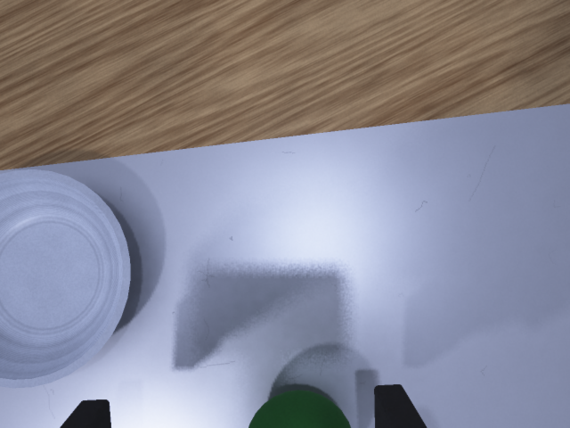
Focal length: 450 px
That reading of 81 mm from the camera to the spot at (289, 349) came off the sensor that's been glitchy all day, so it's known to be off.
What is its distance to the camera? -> 183 mm
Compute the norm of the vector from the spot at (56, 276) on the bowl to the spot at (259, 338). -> 87 mm
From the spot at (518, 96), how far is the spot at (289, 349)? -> 144 mm
